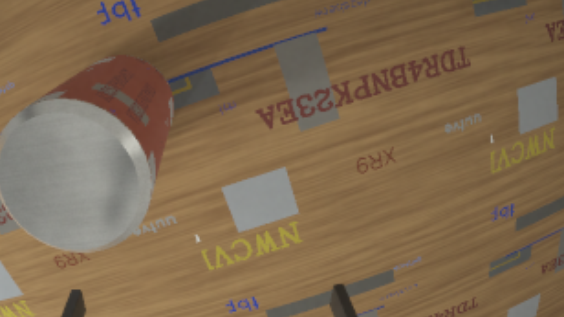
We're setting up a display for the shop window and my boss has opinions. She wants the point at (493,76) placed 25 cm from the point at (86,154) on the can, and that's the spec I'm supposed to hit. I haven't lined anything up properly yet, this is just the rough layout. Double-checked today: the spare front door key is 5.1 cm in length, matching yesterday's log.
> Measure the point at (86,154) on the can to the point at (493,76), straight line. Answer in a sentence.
A string stretched from the point at (86,154) on the can to the point at (493,76) would measure 28.2 cm.
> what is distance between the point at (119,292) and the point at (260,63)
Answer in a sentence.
Measured point to point, the point at (119,292) and the point at (260,63) are 20.9 cm apart.
